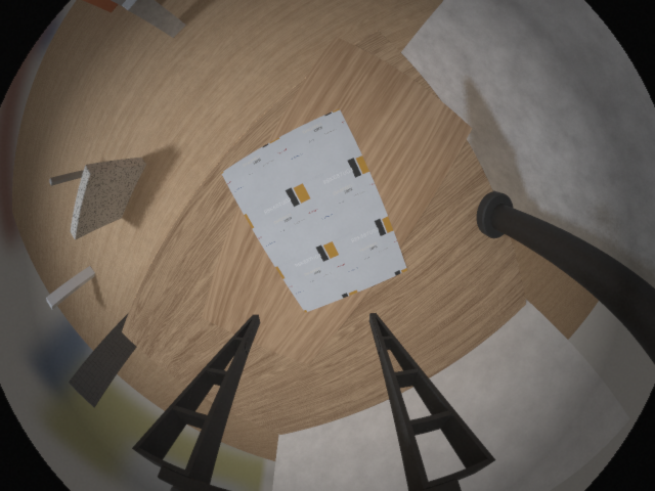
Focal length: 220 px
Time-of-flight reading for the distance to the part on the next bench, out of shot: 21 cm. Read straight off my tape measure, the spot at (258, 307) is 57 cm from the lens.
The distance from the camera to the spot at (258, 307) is 57 cm.
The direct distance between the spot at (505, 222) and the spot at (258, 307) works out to 67 cm.
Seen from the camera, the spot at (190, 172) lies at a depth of 147 cm.
